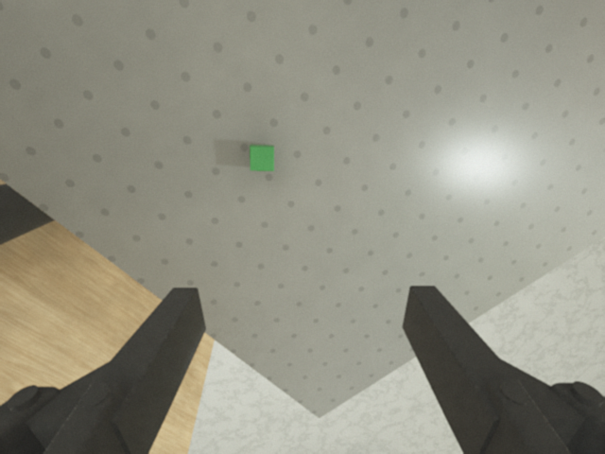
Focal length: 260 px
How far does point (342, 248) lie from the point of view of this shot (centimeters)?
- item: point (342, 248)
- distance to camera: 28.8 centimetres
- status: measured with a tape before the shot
From what you told me, 28.8 centimetres.
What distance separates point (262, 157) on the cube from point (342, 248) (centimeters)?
Straight line: 13.4 centimetres.
